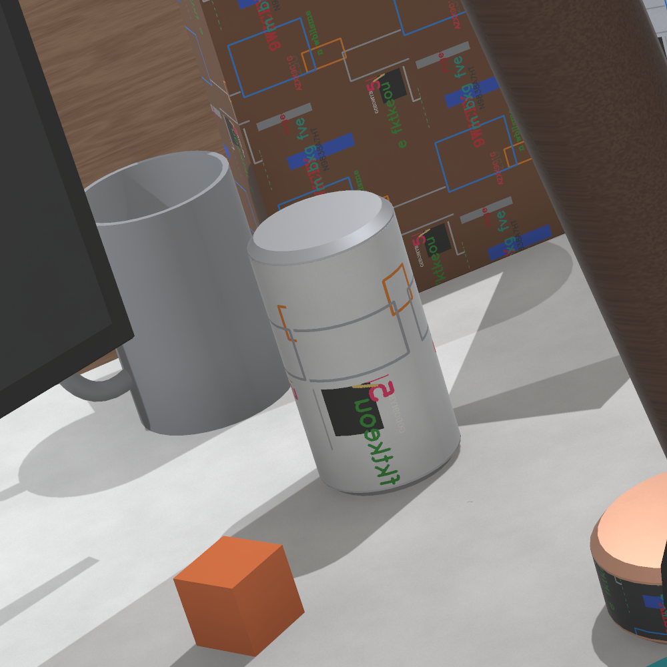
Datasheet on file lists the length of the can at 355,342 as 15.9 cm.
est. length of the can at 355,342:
15.9 cm.
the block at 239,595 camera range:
129.2 cm.
